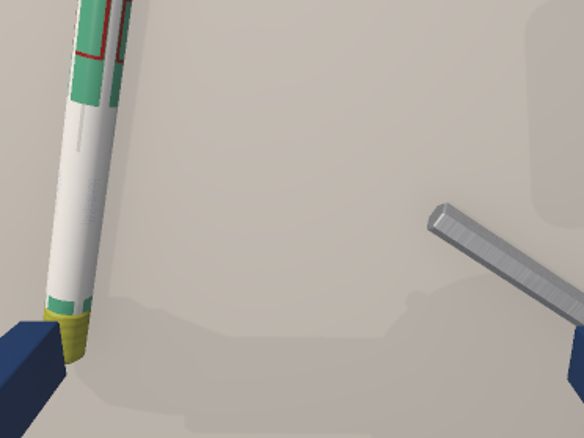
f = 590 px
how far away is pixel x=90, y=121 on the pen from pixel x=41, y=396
2.2 inches
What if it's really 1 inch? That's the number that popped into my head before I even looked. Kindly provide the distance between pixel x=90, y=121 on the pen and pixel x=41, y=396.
2.2 inches
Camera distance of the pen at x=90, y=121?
4.9 inches
